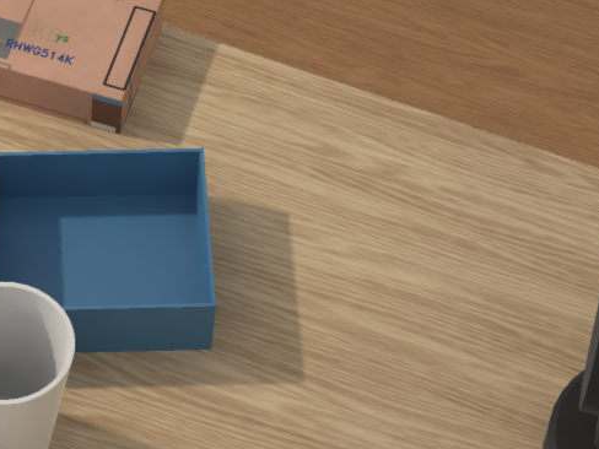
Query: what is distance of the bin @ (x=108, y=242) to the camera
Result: Estimated at 2.1 m.
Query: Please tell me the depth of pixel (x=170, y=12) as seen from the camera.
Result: It's about 3.06 m away.
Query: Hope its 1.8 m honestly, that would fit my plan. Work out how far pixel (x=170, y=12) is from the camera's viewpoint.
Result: It's 3.06 m away.
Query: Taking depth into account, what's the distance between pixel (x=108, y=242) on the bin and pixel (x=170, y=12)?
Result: That's roughly 0.98 m.
